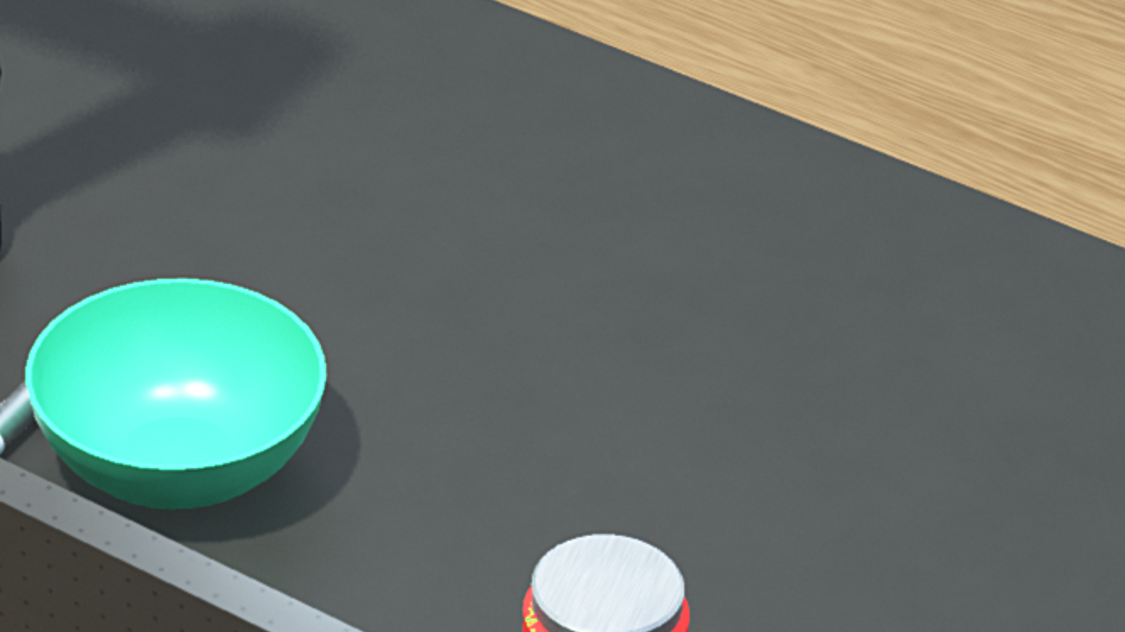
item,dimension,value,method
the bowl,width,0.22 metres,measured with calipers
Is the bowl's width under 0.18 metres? No
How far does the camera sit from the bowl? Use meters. ~3.45 metres
